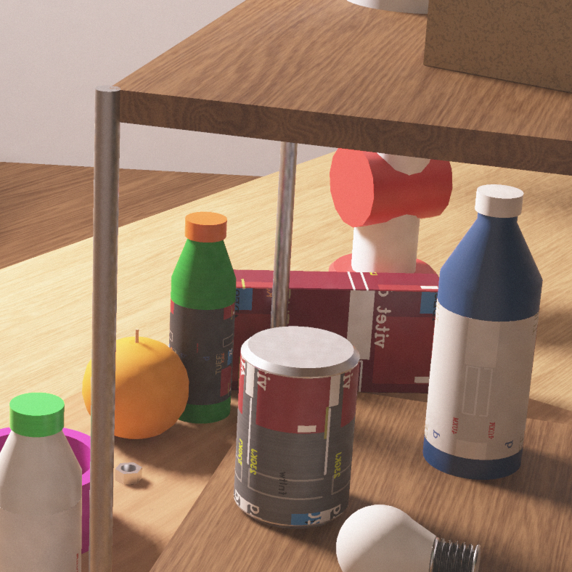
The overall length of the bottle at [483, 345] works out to 198 mm.
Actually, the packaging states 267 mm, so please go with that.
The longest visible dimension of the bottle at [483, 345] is 267 mm.
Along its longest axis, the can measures 170 mm.
